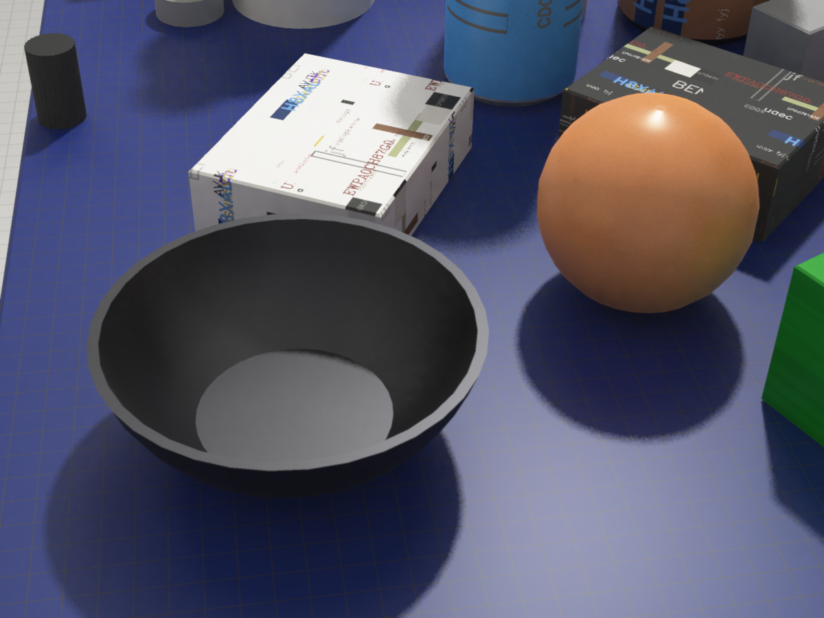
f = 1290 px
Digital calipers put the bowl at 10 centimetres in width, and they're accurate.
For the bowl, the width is 10 centimetres.
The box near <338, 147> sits 41.9 centimetres from the camera.
